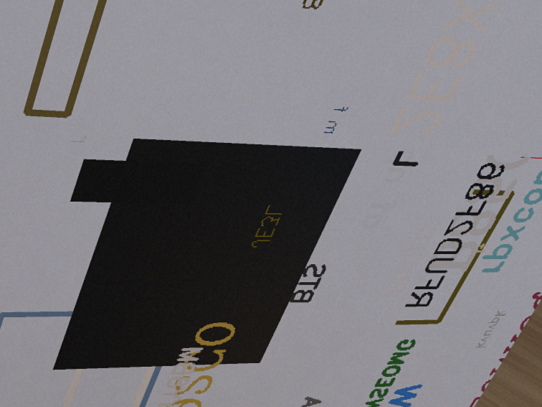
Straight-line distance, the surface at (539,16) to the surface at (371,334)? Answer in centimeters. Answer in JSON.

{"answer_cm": 7.7}

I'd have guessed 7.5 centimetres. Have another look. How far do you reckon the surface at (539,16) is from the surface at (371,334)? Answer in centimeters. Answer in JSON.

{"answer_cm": 7.7}

